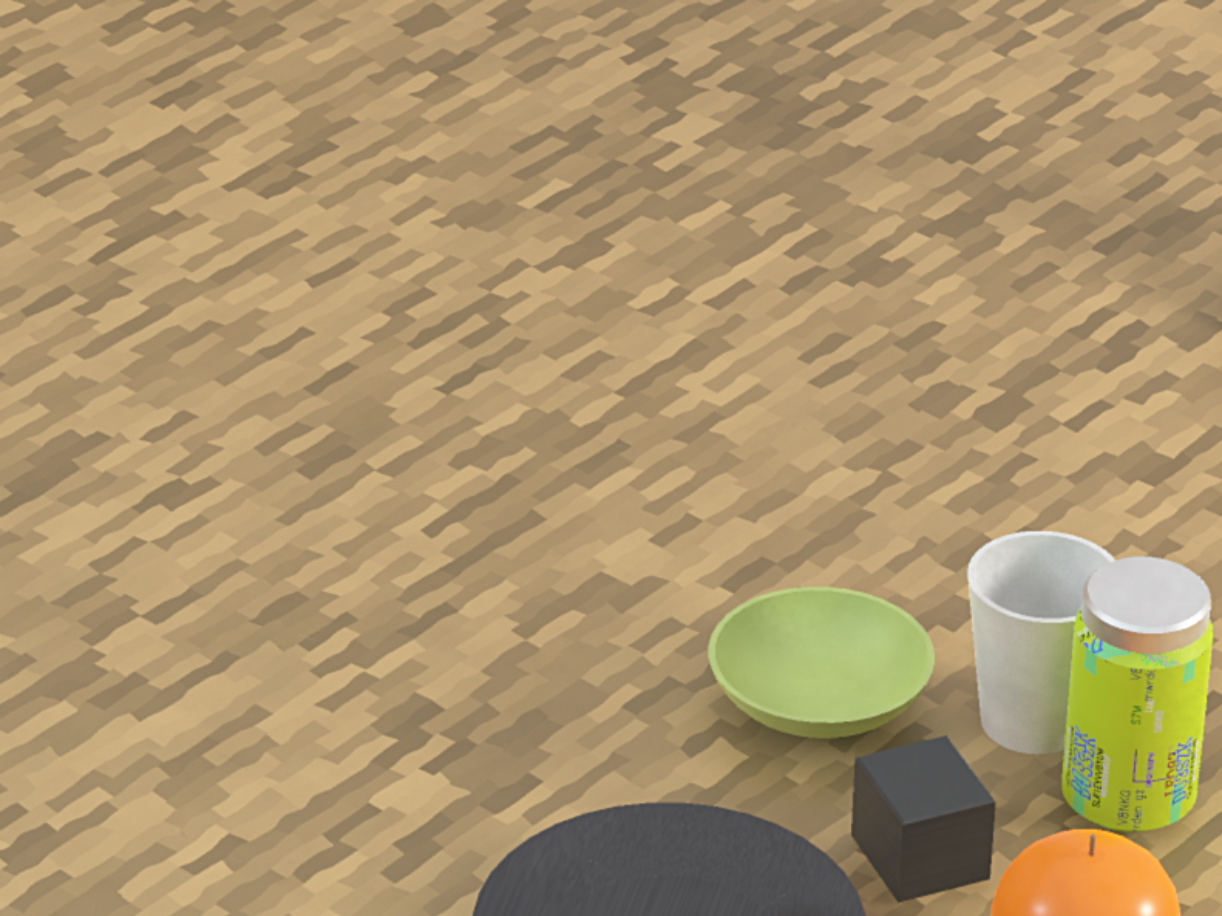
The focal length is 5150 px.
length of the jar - 13 centimeters
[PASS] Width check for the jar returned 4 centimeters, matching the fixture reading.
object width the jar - 4 centimeters
